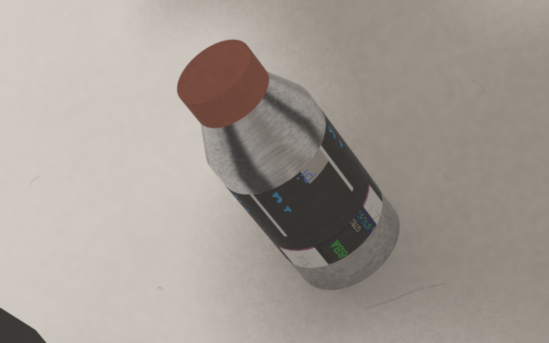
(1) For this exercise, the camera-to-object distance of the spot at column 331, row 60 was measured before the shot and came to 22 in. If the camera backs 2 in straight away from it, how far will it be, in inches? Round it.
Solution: 24 in
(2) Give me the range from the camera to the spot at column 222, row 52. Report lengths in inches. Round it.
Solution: 17 in
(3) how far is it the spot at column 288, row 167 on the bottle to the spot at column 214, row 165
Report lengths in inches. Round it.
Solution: 1 in
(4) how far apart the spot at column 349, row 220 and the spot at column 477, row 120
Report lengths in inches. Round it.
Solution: 3 in
